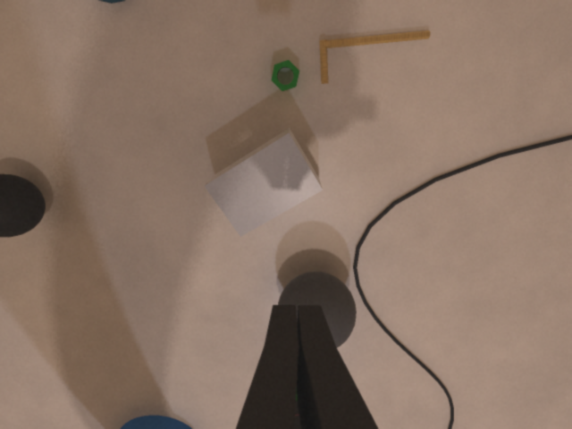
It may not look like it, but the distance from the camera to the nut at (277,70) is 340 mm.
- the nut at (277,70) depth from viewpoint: 340 mm.
